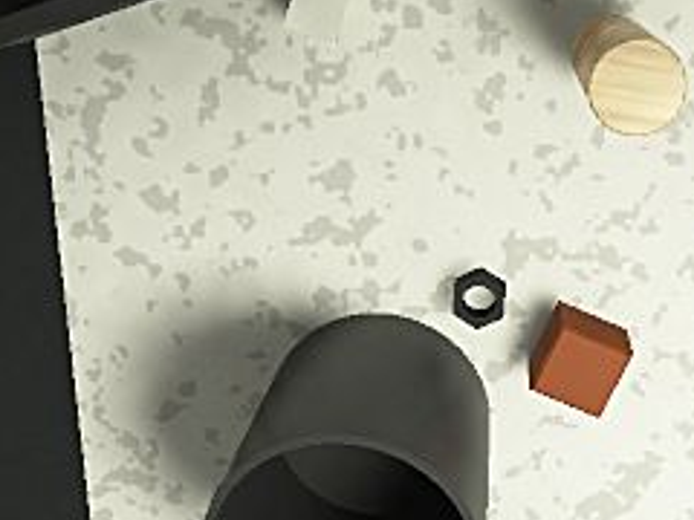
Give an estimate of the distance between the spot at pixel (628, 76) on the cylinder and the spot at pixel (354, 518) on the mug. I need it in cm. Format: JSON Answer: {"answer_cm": 22}
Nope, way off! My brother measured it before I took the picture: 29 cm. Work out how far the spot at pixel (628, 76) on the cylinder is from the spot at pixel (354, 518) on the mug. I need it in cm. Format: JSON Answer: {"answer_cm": 29}
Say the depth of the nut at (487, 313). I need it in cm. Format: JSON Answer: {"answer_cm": 55.3}
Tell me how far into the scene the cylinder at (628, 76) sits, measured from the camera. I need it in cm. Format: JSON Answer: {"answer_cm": 41.4}
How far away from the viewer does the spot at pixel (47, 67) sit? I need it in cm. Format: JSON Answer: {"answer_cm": 55.6}
